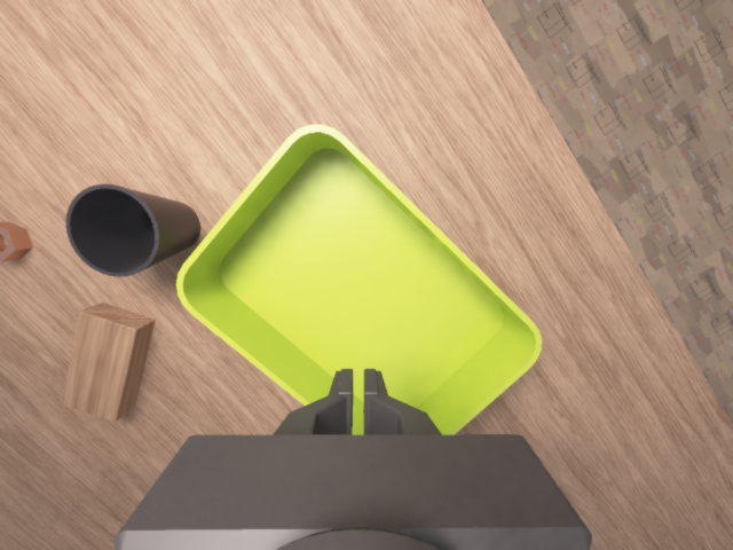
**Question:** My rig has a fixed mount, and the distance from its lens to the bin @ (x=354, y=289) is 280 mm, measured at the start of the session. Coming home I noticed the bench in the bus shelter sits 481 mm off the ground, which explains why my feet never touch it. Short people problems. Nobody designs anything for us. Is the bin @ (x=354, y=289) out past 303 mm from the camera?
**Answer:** no

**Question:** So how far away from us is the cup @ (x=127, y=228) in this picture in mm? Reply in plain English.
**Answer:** Depth: 245 mm.

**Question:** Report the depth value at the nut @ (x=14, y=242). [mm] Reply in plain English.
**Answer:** That's 262 mm.

